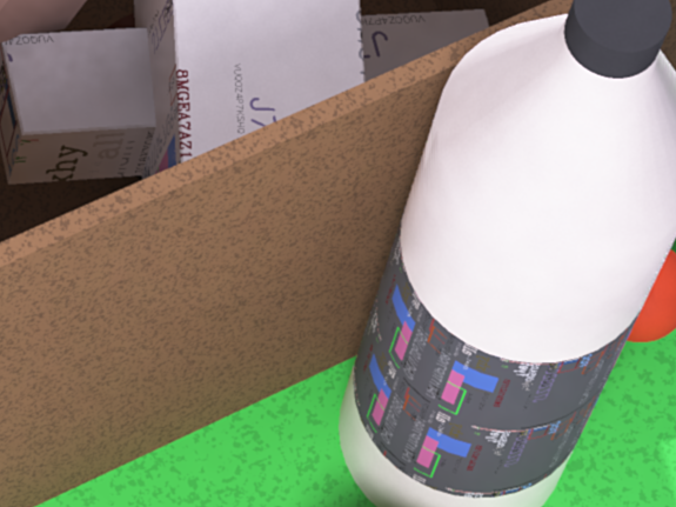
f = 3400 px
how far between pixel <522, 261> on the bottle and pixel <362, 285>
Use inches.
6.7 inches
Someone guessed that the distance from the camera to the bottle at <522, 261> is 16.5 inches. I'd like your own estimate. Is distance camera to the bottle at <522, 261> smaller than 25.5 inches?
Nope
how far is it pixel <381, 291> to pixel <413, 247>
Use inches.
2.4 inches
